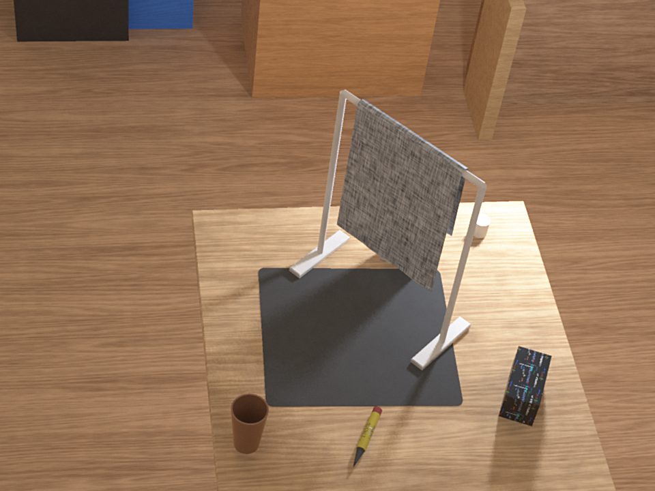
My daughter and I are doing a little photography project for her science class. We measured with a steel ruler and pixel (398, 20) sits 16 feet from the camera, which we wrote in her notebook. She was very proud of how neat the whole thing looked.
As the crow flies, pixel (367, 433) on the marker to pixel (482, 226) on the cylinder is 2 feet.
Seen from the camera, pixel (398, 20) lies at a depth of 16 feet.
